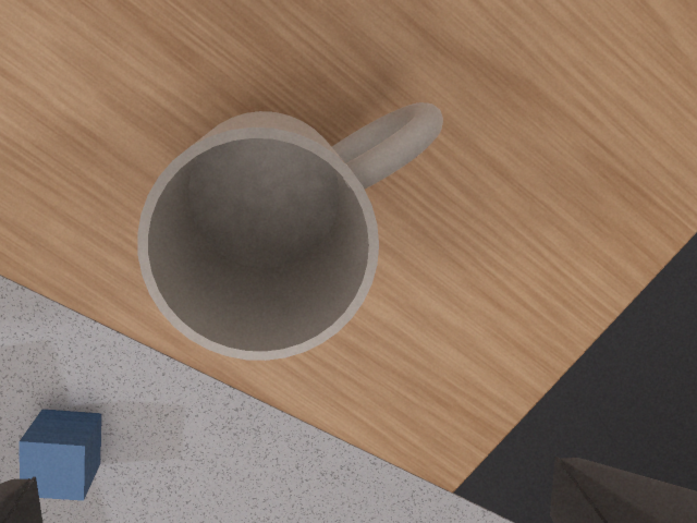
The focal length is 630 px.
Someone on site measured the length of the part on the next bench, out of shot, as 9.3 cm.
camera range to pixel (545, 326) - 30.4 cm
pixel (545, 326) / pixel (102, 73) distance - 22.8 cm
